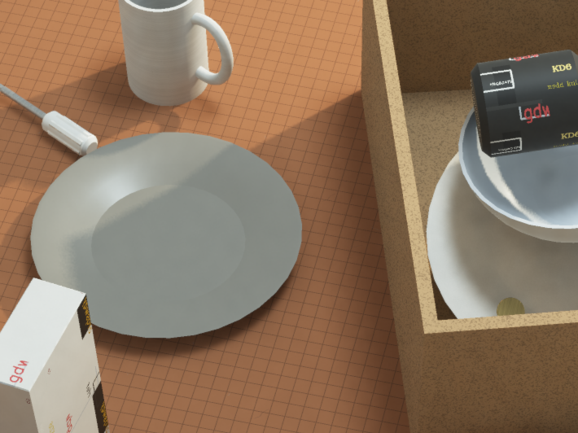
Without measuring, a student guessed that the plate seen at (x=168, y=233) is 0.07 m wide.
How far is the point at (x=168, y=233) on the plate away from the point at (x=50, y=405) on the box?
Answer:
0.3 m
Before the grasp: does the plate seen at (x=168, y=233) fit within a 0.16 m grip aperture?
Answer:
no
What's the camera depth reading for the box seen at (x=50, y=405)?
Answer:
1.27 m
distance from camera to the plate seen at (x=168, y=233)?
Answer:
1.54 m
